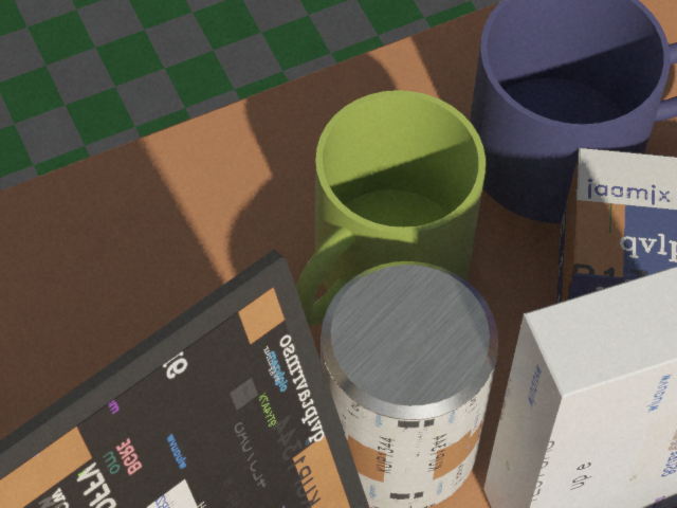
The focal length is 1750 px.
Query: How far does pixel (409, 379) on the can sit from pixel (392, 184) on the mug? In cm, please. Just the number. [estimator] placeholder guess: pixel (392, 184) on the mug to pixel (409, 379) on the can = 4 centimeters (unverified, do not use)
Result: 18.8
